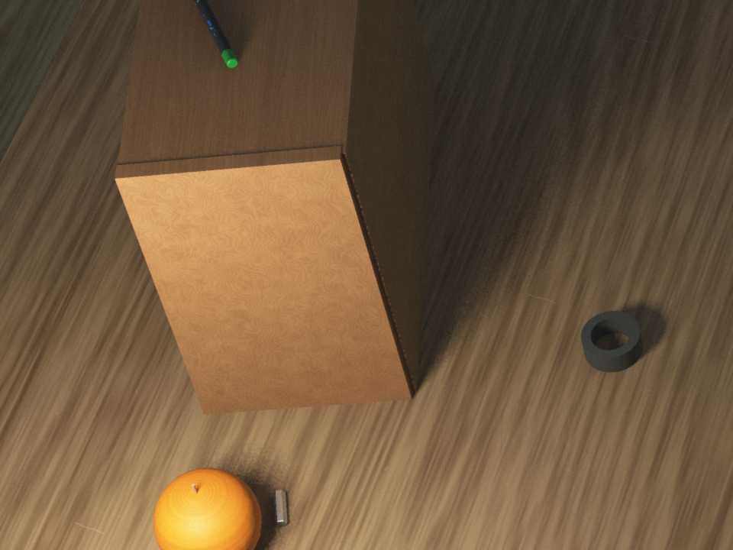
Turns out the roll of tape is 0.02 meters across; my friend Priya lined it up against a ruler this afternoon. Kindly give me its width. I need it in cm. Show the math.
Real size = 2.0 cm (from the question)
There's nothing to calculate: the width is 2.0 cm.
